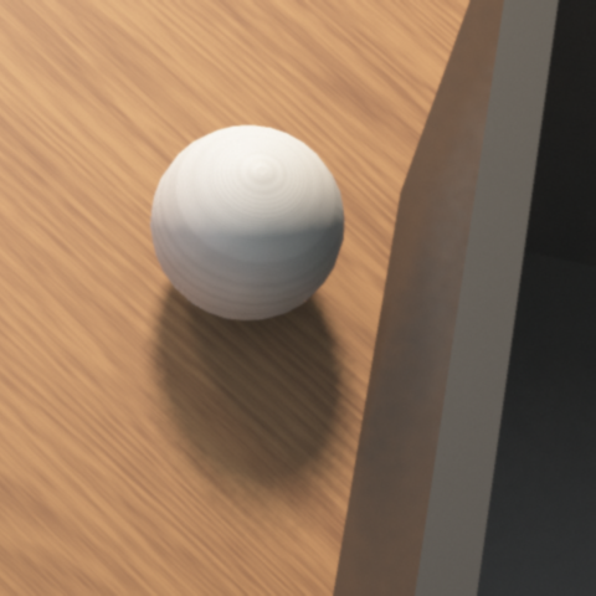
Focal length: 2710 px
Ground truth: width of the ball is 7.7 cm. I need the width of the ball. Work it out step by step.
Physical size: about 7.7 cm (given)
There's nothing to calculate: the width is 7.7 cm.
